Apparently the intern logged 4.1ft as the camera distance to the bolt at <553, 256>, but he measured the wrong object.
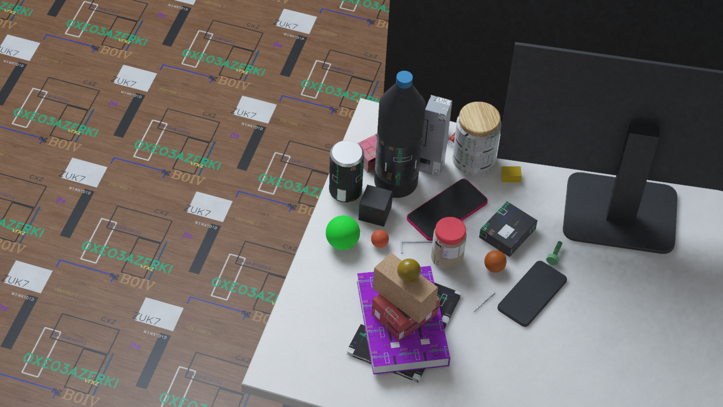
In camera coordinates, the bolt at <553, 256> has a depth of 9.9ft.
